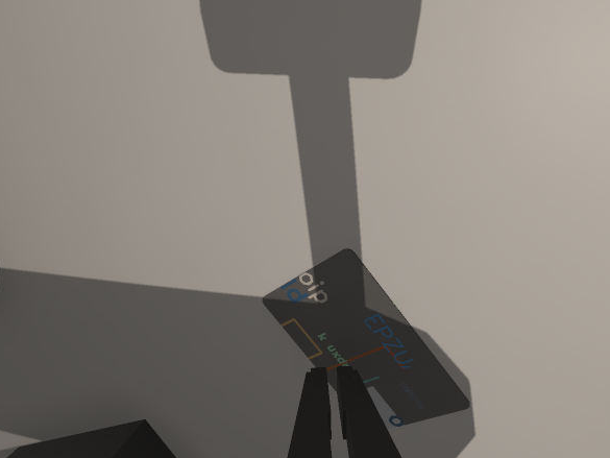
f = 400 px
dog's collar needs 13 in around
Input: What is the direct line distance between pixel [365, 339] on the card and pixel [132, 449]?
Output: about 7 in
